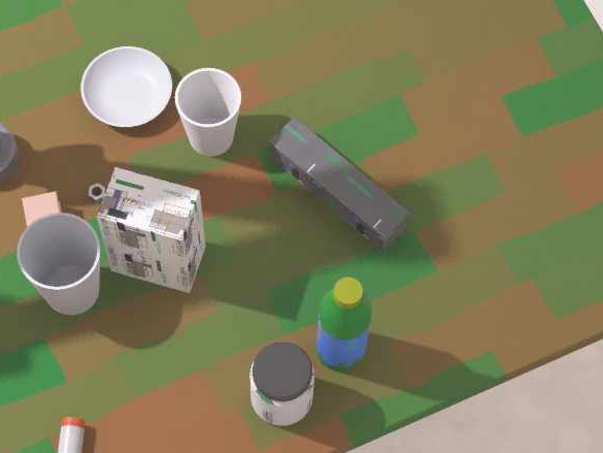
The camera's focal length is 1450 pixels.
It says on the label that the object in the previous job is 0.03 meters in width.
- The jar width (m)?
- 0.07 meters.
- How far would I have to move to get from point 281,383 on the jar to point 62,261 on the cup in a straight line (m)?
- 0.32 meters.
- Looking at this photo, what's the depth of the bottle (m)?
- 1.54 meters.
